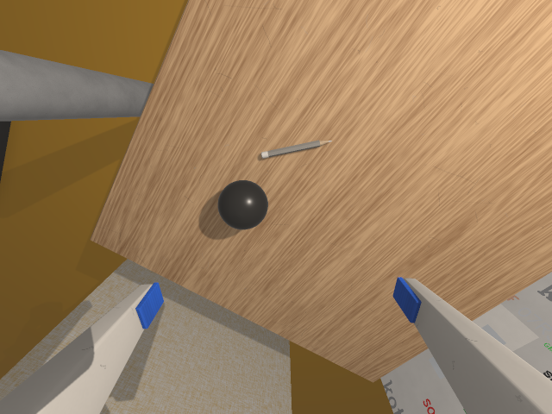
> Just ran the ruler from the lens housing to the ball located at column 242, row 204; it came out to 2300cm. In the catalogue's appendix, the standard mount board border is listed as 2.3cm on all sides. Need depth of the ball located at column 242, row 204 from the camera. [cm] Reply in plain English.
Roughly 23.7cm. The 2300cm figure must have the wrong number or unit.
